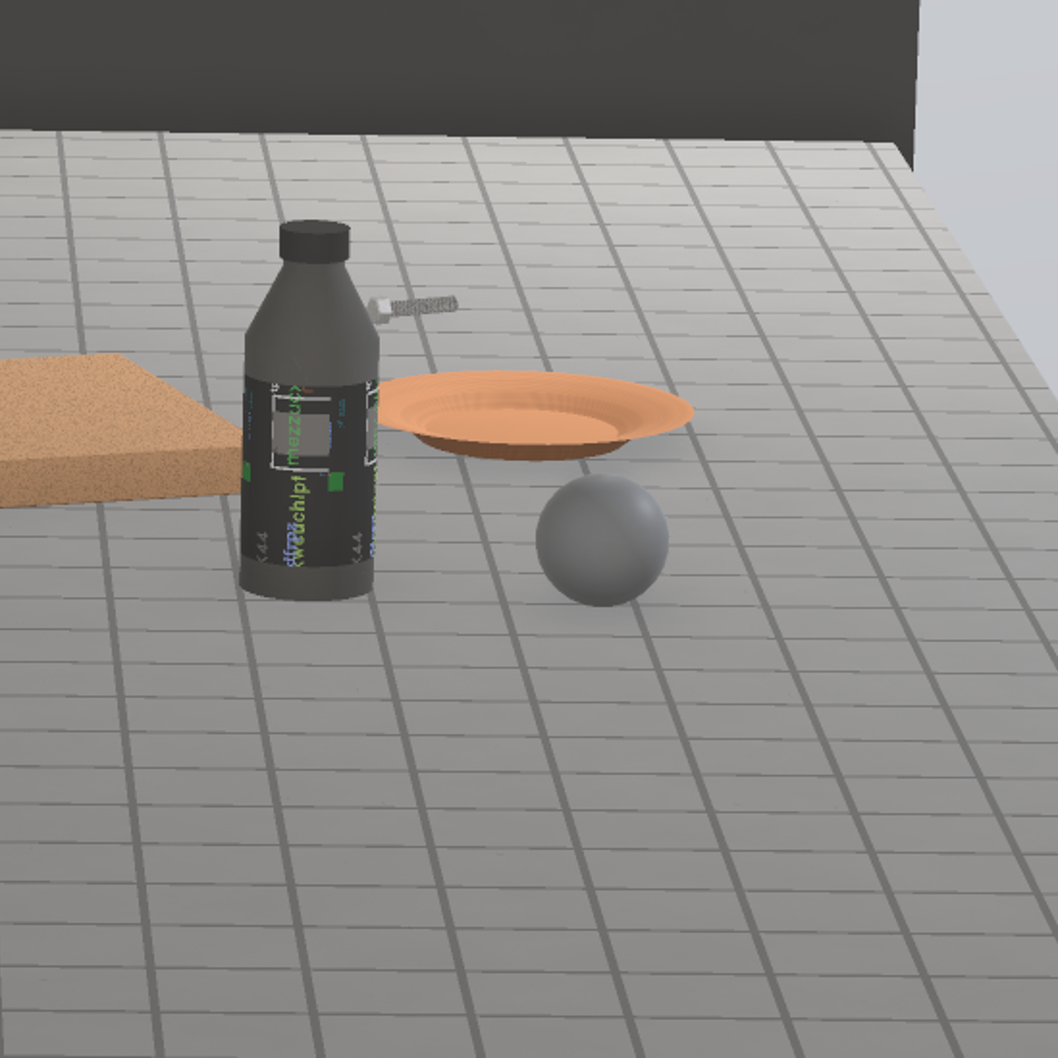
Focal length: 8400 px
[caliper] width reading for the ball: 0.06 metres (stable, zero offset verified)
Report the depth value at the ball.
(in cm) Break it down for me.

Physical size = 6.0 cm (given)
Endpoints: (536, 539), (667, 539)
Size in pixels = 667 − 536 = 131 px
Depth = focal length × physical size / size in pixels = 8400 × 6.0 / 131 = 384.7 cm
